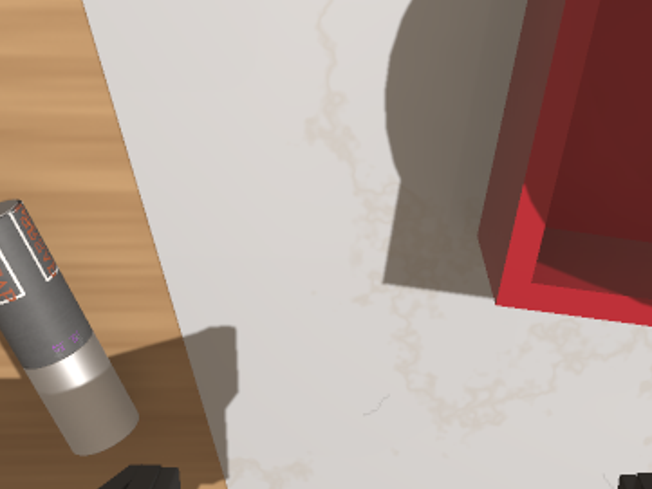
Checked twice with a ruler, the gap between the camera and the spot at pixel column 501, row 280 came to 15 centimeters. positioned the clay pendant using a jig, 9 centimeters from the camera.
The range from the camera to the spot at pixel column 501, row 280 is 15 centimeters.
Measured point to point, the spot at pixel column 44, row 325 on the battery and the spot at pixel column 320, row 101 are 7 centimeters apart.
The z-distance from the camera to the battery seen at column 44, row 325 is 18 centimeters.
